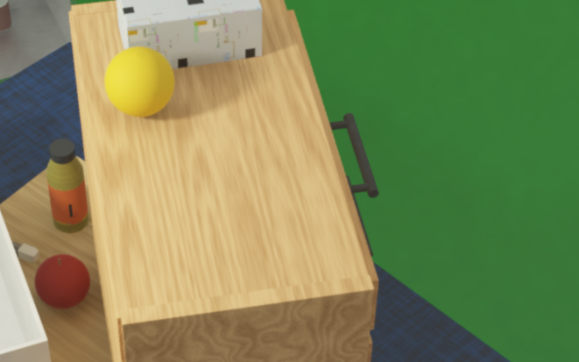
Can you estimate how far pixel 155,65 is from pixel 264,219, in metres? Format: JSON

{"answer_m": 0.18}

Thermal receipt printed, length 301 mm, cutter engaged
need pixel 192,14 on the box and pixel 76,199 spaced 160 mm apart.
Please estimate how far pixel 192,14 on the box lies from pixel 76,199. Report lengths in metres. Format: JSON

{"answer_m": 0.43}

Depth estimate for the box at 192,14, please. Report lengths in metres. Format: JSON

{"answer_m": 1.46}

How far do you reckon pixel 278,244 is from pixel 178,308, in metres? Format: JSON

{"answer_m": 0.11}

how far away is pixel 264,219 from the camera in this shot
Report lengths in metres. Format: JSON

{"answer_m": 1.36}

